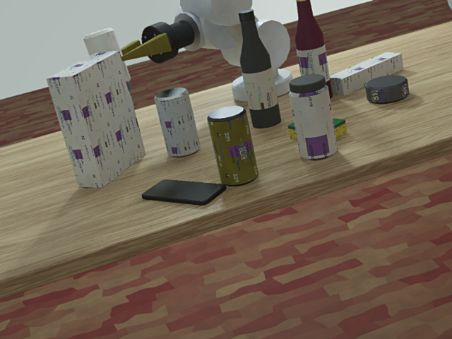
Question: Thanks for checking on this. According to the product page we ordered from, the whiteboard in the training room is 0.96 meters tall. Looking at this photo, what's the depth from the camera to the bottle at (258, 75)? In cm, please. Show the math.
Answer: Actual size ≈ 23.5 cm
Edge pixels: (245, 9), (267, 127)
Apparent size = √((267 - 245)² + (127 - 9)²) = 120 px
Focal length ≈ 740 px
Depth = focal length × actual size / apparent size = 740 × 23.5 / 120 = 144.9 cm
